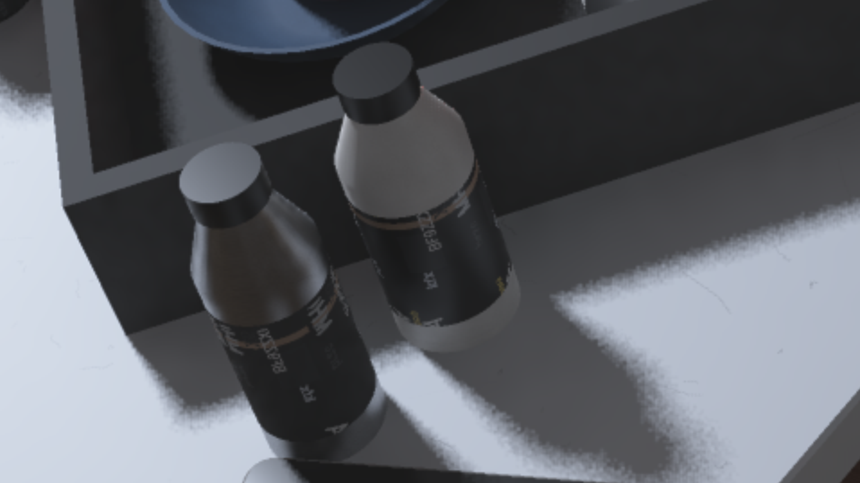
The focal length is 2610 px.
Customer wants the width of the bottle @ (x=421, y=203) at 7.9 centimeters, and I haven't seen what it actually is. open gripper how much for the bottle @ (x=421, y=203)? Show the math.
Distance: about 96.9 cm
Endpoints: (356, 219), (479, 174)
Size in pixels = sqrt((479 - 356)^2 + (219 - 174)^2) = 131 px
True size = distance * size in pixels / focal length = 96.9 * 131 / 2610 = 4.9 cm
